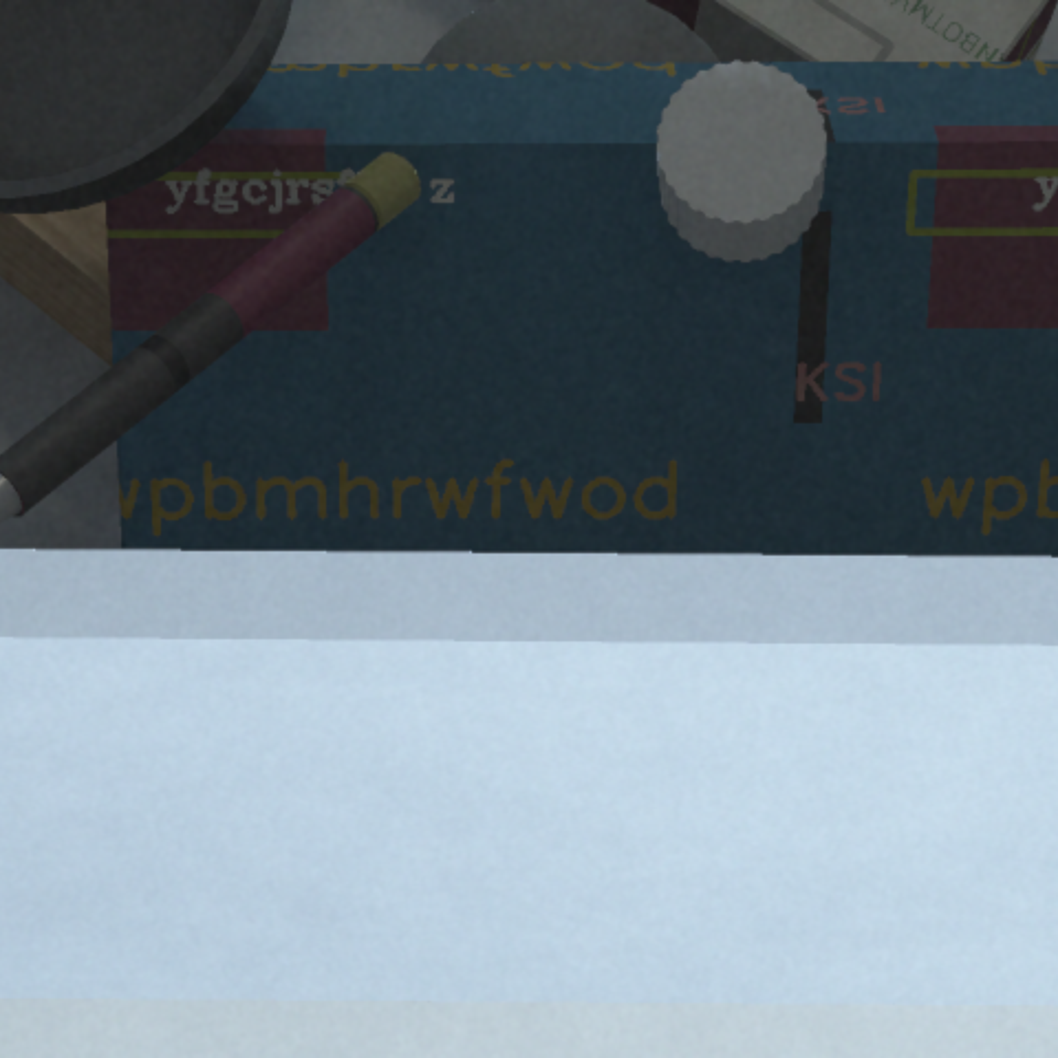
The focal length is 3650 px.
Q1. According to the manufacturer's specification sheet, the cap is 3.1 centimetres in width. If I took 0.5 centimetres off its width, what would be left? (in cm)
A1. 2.6

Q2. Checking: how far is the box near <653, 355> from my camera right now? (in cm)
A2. 73.9

